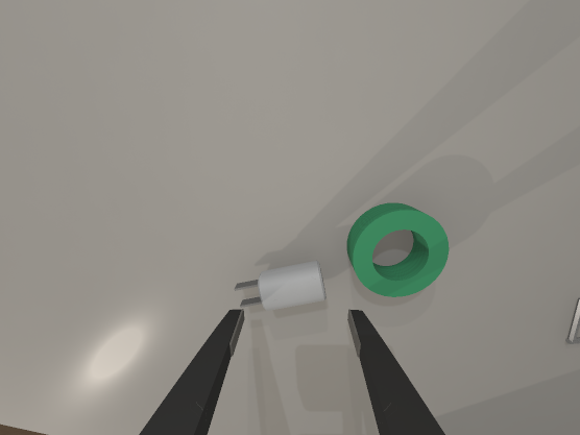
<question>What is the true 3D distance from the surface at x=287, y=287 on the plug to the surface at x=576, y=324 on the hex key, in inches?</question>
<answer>I'd say 8.2 inches.</answer>
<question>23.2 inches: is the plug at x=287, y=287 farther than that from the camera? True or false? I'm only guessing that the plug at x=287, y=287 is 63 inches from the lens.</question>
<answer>False.</answer>
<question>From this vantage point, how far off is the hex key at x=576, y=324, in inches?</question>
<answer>Looks like 6.1 inches.</answer>
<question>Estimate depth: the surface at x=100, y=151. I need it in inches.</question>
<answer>Maybe 5.6 inches.</answer>
